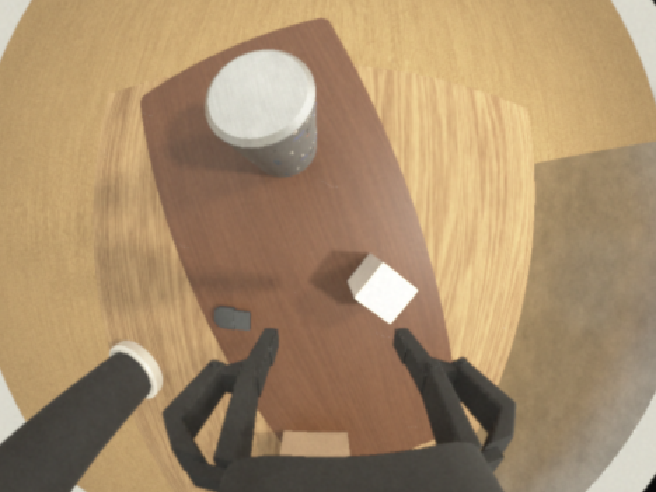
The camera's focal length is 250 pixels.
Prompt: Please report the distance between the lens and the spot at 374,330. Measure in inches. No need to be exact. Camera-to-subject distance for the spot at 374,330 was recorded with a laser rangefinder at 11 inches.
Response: 11 inches from the camera.

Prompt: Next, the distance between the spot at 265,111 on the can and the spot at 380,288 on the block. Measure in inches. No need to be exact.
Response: Straight line: 6 inches.

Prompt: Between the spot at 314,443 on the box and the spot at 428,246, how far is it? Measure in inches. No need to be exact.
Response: Straight line: 12 inches.

